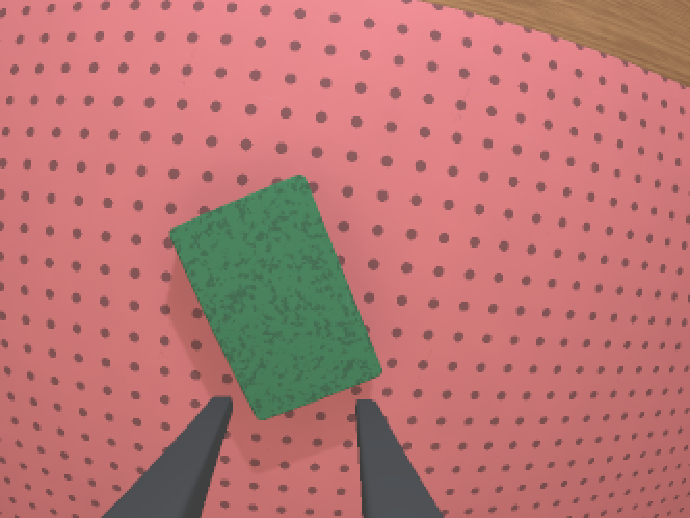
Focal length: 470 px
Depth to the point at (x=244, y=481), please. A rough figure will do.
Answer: Estimated at 0.28 m.
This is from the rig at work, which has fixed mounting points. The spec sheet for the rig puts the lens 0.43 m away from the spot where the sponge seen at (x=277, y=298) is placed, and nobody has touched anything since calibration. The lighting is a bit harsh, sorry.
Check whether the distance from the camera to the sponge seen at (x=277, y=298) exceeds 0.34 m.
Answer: yes
